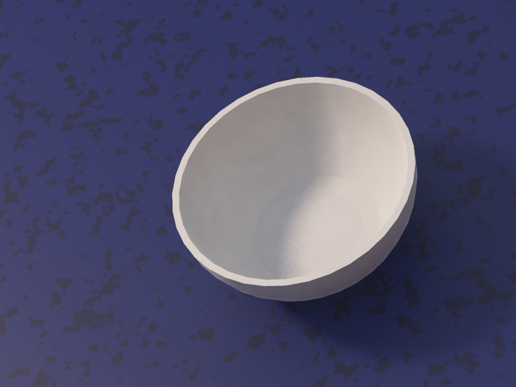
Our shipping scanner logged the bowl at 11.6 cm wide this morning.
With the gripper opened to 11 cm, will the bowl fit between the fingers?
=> no
